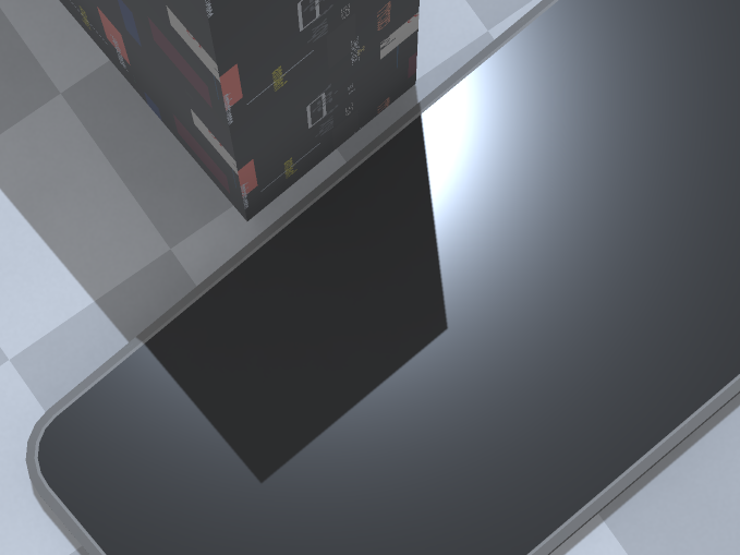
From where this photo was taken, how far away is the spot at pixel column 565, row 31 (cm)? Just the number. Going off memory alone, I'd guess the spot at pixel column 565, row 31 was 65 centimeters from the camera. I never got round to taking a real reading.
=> 56.1
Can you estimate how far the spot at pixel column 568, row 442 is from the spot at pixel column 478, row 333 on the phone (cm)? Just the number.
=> 2.2
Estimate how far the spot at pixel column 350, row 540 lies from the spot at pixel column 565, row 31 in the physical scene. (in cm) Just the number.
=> 8.8
